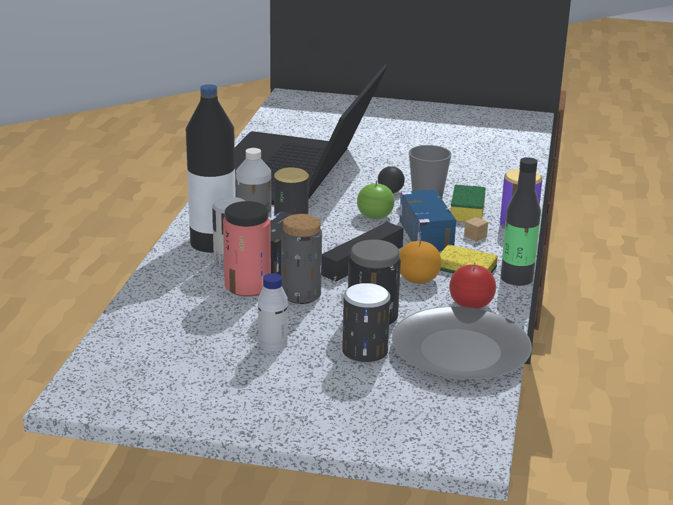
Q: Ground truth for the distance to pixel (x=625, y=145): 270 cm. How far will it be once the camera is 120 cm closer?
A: 150 cm
